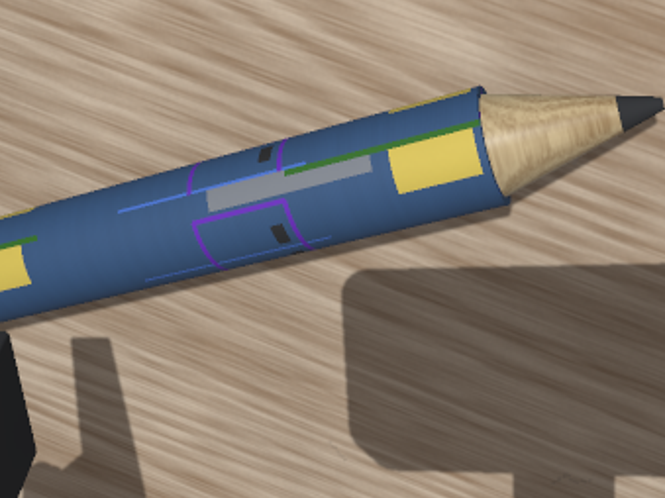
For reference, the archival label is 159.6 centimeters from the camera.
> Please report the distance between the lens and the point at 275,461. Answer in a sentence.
The distance from the camera to the point at 275,461 is 18.5 centimeters.
